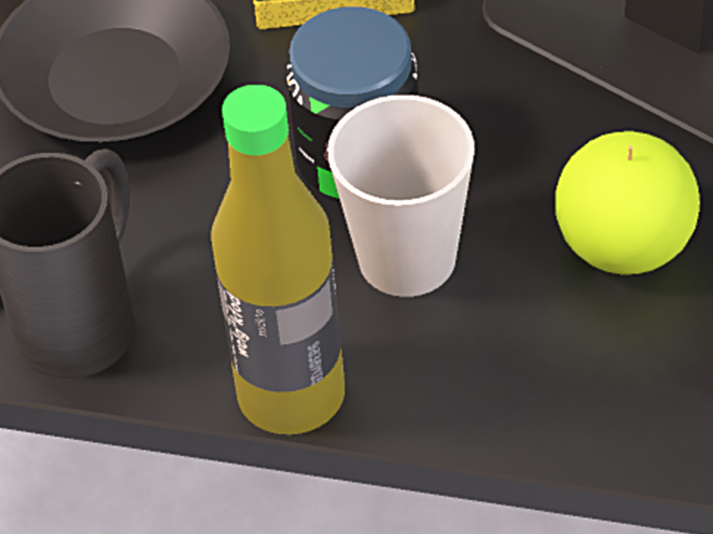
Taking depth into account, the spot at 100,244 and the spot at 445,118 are 0.2 meters apart.
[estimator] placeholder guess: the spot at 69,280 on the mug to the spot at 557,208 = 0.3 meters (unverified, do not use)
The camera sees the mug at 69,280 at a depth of 1.24 meters.
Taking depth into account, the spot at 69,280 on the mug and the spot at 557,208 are 0.28 meters apart.
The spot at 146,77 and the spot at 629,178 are 0.33 meters apart.
